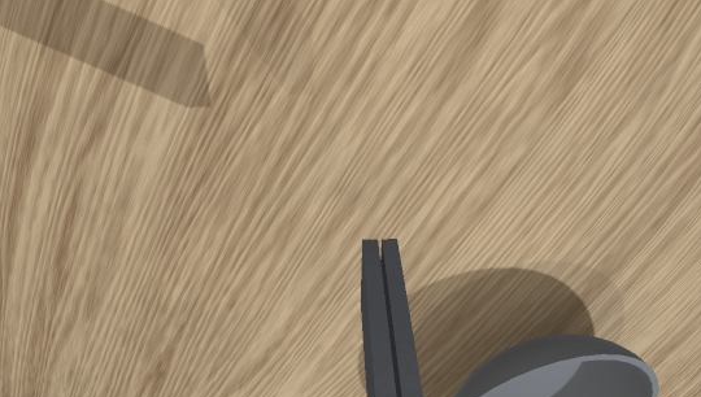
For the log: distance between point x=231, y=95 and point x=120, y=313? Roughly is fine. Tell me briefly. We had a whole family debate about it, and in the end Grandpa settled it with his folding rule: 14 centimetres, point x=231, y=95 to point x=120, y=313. I get 14 centimetres.
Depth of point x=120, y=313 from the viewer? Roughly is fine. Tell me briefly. Depth: 26 centimetres.
